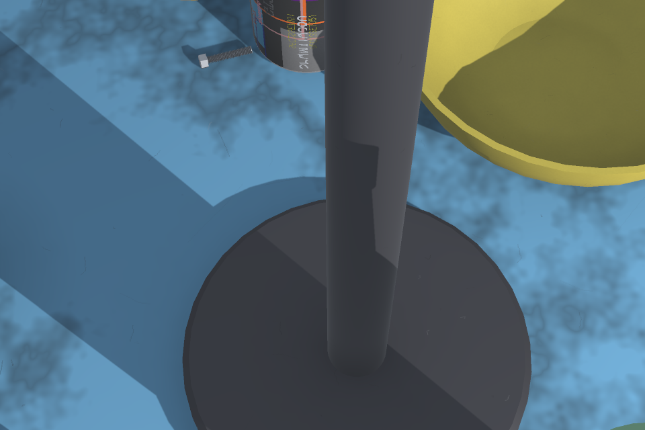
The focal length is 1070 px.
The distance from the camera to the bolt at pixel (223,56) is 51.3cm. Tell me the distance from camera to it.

51.3cm.

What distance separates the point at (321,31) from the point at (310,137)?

5cm.

